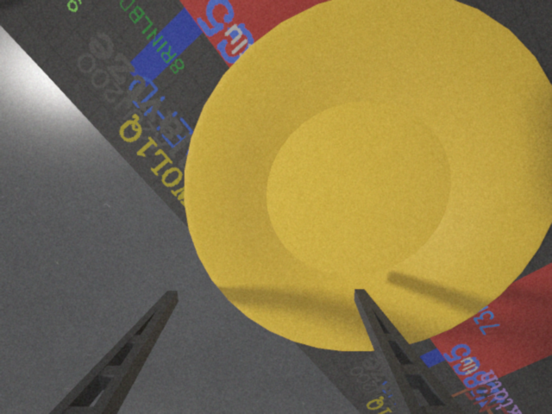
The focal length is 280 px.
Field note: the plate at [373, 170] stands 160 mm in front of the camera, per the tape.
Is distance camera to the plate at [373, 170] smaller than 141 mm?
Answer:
No.
